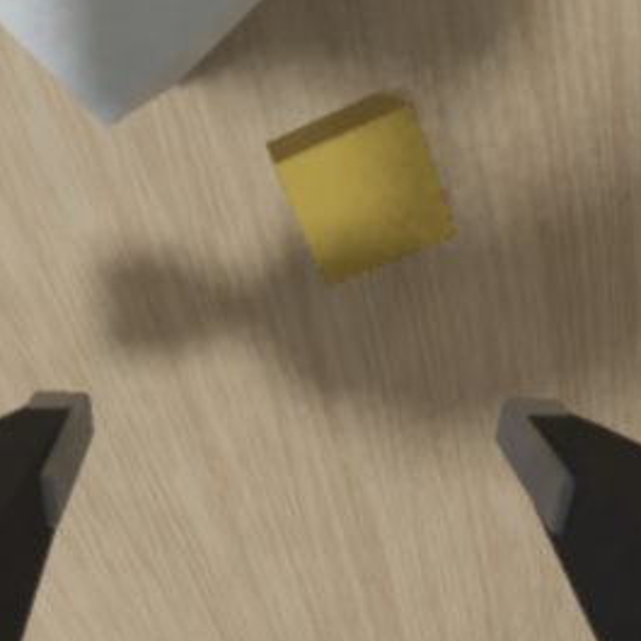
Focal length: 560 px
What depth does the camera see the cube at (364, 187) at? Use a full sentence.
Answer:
Measured from the camera, the cube at (364, 187) is 4.6 in away.
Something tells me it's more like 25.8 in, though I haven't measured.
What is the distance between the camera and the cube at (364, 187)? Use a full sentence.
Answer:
The range from the camera to the cube at (364, 187) is 4.6 in.
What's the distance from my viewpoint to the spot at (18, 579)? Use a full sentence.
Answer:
Relative to the camera, the spot at (18, 579) sits at a depth of 2.9 in.
